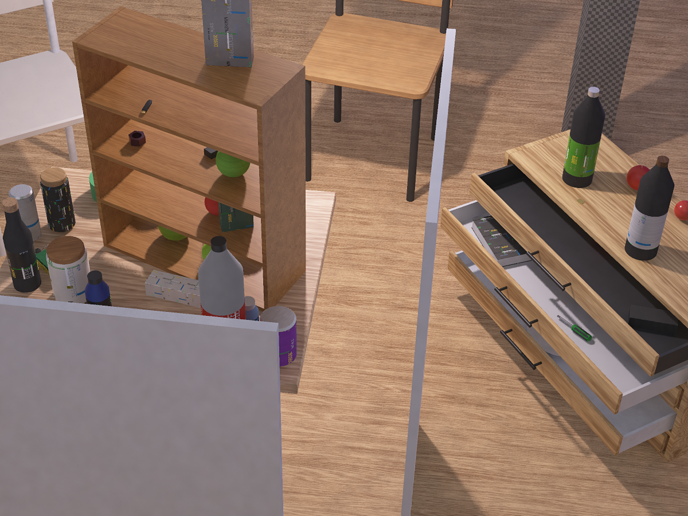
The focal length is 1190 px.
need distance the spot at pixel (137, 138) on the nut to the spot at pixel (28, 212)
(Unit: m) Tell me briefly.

They're about 0.3 m apart.

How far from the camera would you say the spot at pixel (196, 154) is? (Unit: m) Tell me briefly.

2.5 m.

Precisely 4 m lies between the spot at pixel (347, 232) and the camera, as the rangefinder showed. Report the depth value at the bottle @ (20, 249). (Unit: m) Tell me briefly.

Depth: 2.5 m.

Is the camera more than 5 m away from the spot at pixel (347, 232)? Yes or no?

No.

